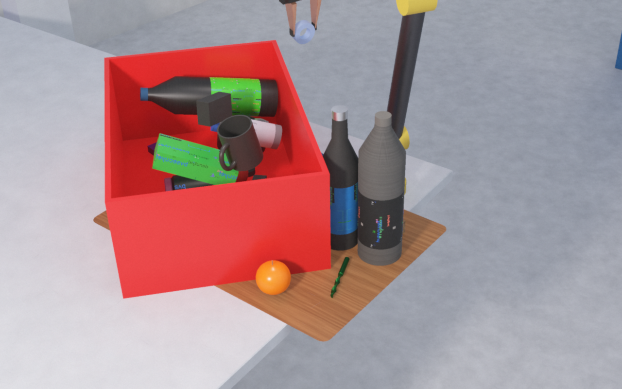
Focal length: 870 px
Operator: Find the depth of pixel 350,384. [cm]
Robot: Roughly 260 cm
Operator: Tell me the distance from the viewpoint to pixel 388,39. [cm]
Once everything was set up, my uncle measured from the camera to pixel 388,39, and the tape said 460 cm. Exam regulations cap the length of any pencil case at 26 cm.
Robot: 460 cm
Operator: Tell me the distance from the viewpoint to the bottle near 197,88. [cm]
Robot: Roughly 195 cm
